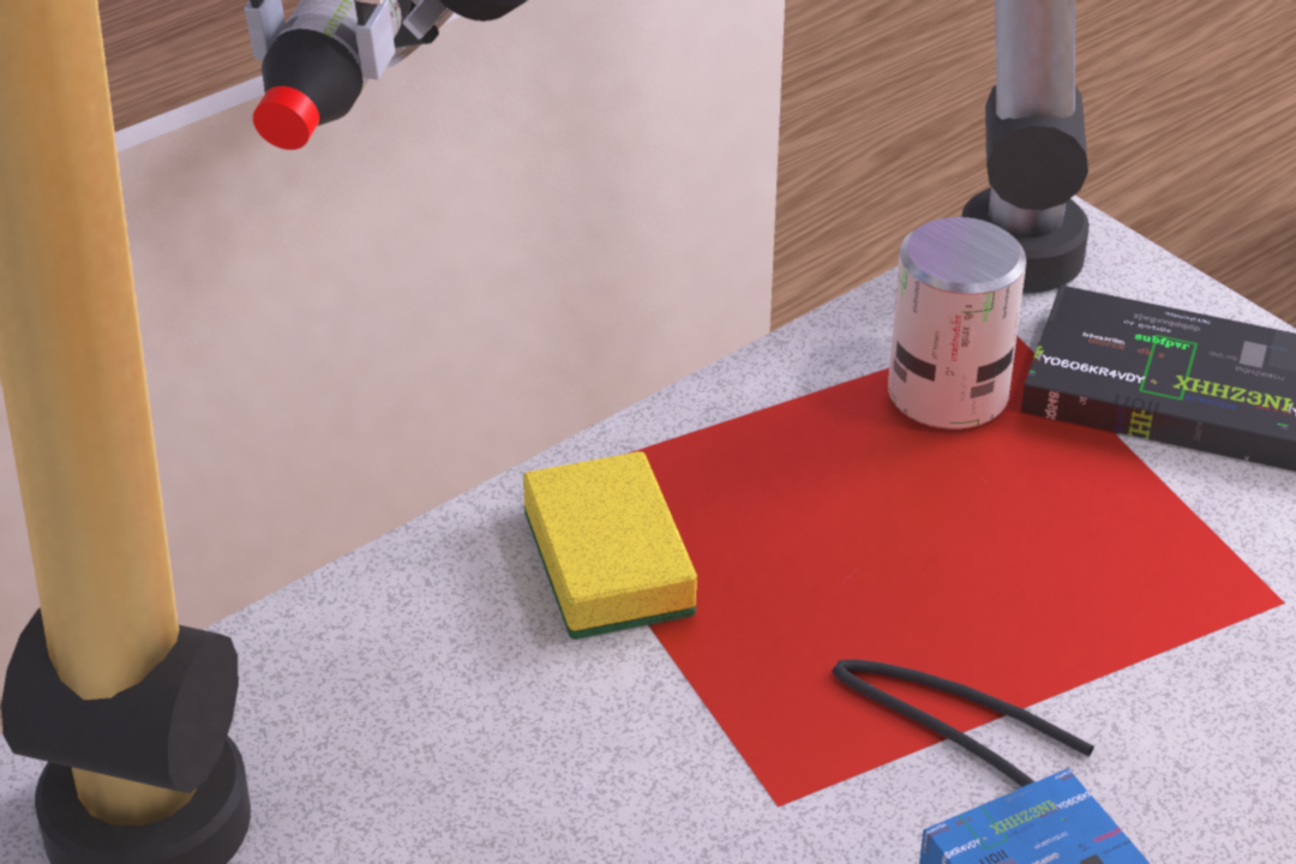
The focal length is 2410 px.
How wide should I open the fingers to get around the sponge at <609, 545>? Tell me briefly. Measured across, the sponge at <609, 545> comes to 76mm.
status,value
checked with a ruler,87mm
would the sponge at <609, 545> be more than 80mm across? Yes.
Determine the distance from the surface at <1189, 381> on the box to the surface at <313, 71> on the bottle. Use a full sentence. Going straight from the surface at <1189, 381> on the box to the surface at <313, 71> on the bottle covers 647mm.
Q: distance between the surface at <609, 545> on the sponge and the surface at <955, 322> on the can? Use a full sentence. The direct distance between the surface at <609, 545> on the sponge and the surface at <955, 322> on the can works out to 279mm.
